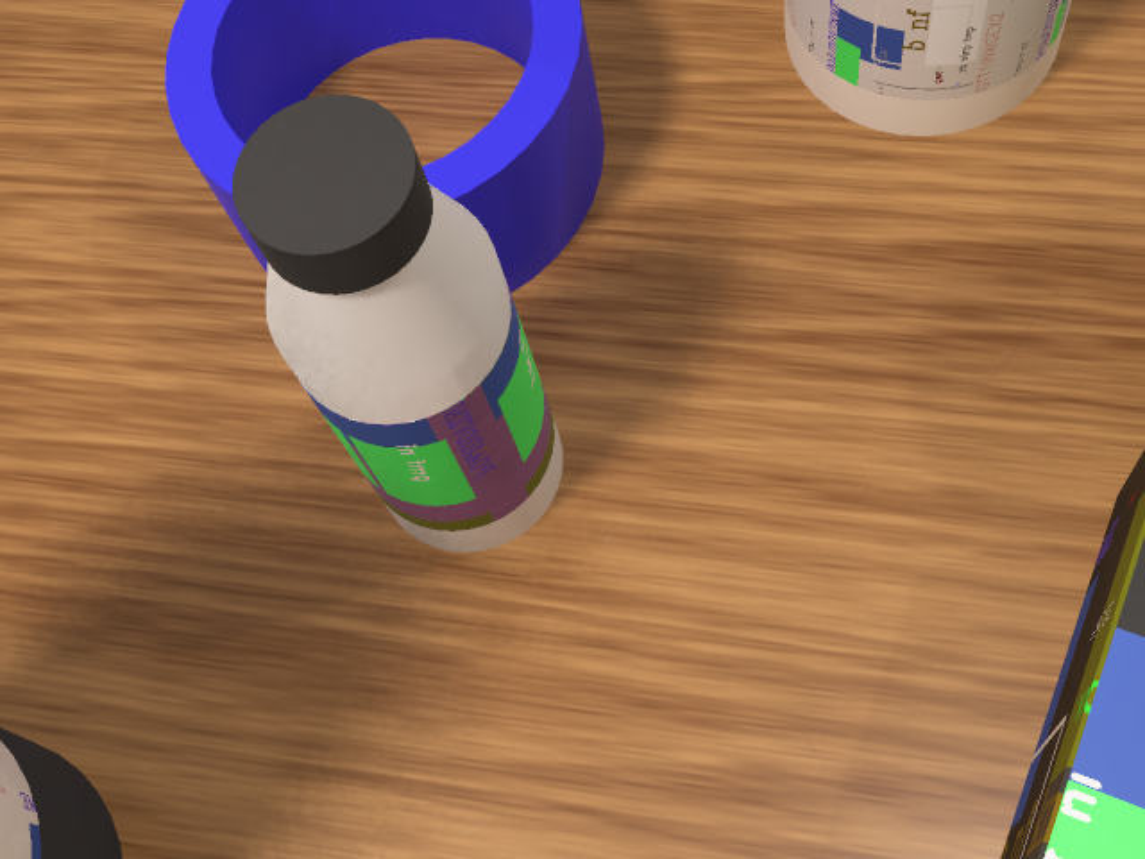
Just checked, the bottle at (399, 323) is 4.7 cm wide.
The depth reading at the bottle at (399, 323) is 28.3 cm.
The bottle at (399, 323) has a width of 4.7 cm.
